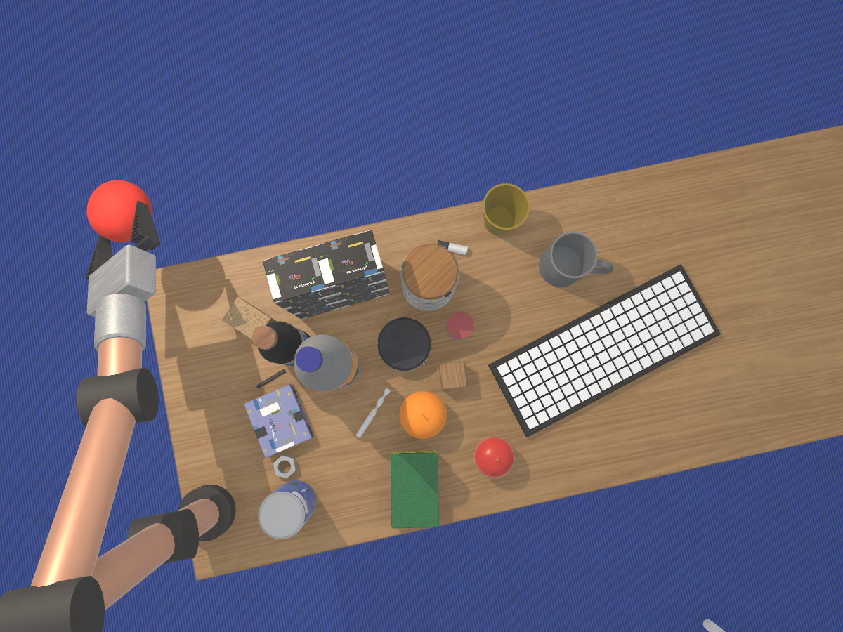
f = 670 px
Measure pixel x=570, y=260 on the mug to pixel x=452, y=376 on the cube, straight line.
27.7 cm
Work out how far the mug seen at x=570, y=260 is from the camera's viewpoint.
110.3 cm
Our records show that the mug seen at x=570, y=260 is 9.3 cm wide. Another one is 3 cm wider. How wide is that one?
12.3 cm
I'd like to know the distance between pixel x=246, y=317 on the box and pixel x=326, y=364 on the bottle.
27 cm
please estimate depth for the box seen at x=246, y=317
104.9 cm
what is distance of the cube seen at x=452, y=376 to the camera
104.9 cm
